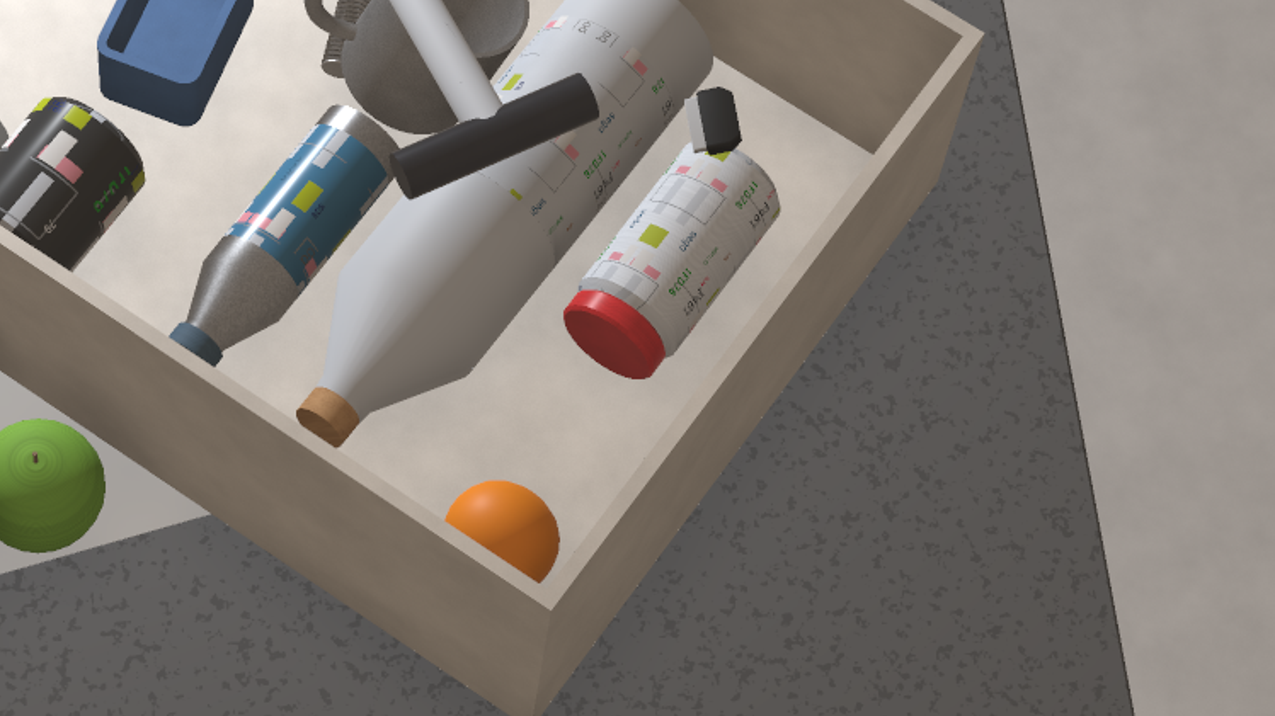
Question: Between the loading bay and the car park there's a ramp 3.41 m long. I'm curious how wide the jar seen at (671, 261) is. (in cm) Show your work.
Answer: Distance from the camera ≈ 228.6 cm
Opposite edges: (625, 223), (717, 293)
Size in pixels = √((717 - 625)² + (293 - 223)²) = 116 px
Focal length ≈ 4250 px
Real size = distance from the camera × size in pixels / focal length = 228.6 × 116 / 4250 = 6.2 cm
